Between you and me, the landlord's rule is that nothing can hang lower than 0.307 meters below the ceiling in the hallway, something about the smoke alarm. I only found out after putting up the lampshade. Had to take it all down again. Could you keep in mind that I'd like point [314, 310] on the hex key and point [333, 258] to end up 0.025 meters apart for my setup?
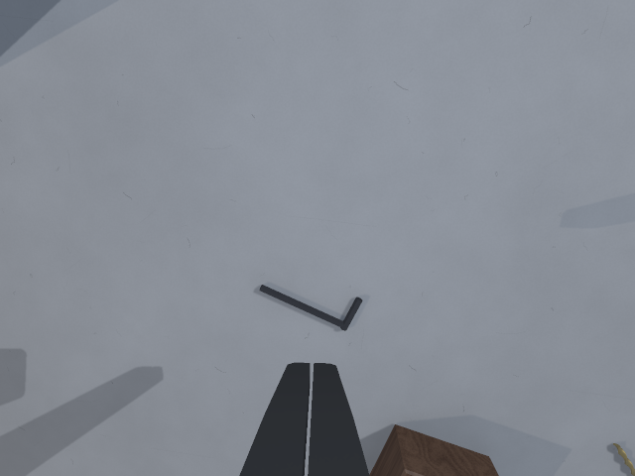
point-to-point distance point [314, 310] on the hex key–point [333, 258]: 0.03 meters
